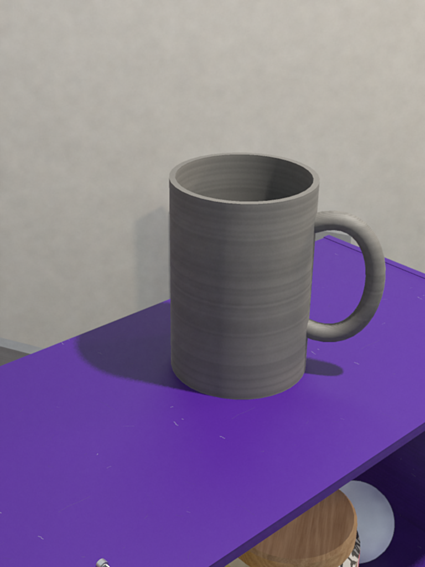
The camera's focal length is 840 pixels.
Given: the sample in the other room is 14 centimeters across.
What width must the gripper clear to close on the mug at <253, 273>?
10.8 centimeters

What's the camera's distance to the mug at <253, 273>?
39.9 centimeters

